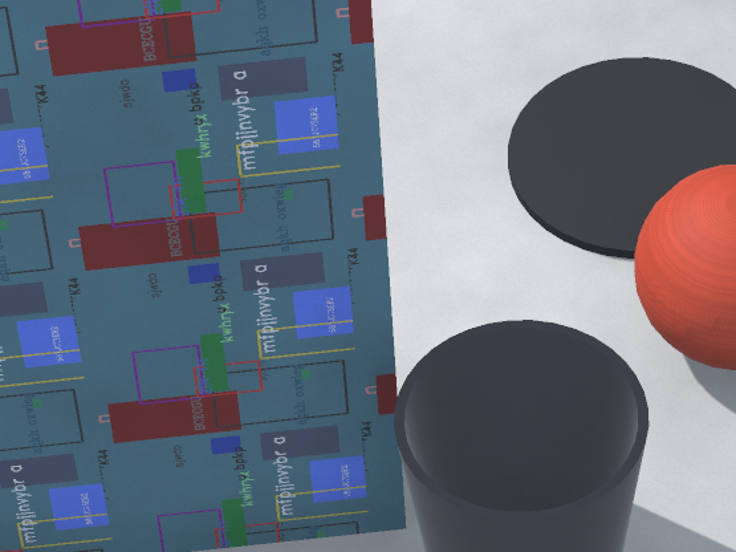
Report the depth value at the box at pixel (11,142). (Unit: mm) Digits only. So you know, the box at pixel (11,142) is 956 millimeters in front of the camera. 956
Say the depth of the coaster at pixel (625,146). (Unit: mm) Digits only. 1198
